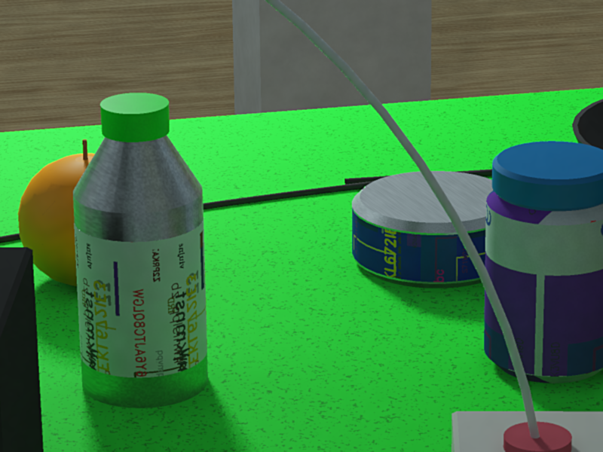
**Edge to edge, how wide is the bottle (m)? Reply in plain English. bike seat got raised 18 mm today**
The bottle has a width of 0.057 metres.

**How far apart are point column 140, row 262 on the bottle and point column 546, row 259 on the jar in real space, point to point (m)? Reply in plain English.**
In the real scene, point column 140, row 262 on the bottle and point column 546, row 259 on the jar are separated by 0.18 metres, point to point.

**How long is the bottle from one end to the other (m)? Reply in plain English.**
The true length of the bottle, not its pixel size, is 0.14 metres.

